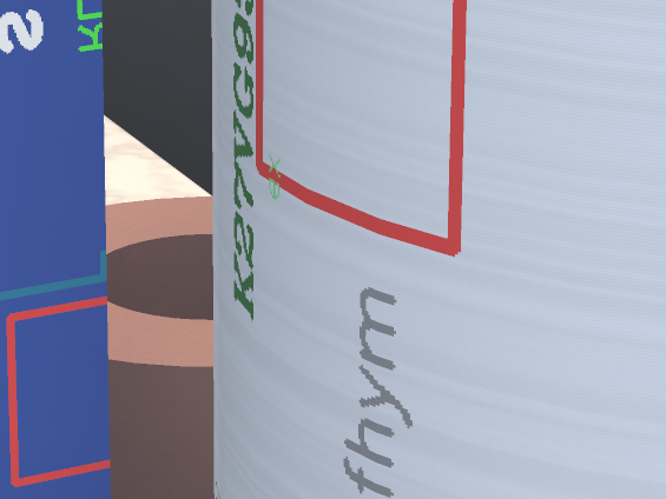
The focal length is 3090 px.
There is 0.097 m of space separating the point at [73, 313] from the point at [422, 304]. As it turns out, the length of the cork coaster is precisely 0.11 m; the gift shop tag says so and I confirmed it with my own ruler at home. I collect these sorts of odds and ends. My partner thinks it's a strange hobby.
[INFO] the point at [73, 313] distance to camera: 0.288 m
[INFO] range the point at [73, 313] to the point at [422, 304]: 0.097 m
